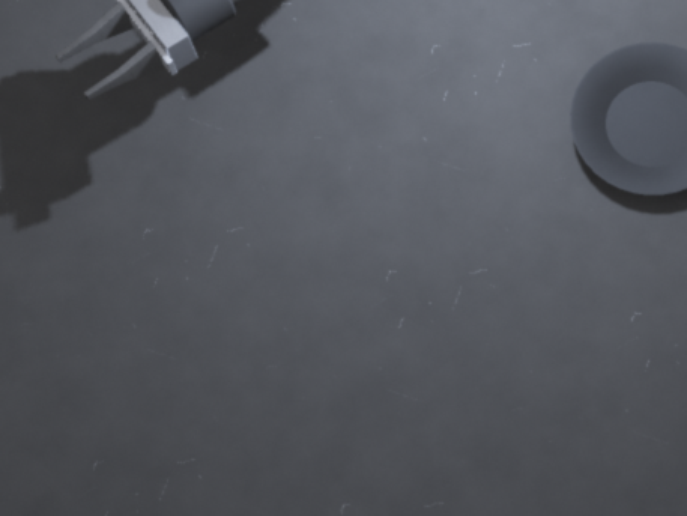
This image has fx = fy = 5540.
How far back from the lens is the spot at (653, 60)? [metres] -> ~5.23 metres
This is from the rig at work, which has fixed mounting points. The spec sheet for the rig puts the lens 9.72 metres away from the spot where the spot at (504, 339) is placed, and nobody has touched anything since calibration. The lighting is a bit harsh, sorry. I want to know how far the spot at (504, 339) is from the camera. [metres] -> 9.72 metres
